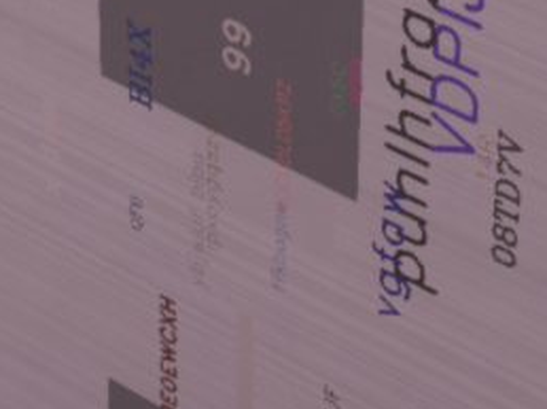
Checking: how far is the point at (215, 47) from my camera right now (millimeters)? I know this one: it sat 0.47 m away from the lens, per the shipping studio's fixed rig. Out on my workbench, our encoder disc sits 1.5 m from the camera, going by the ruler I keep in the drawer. 470 mm.
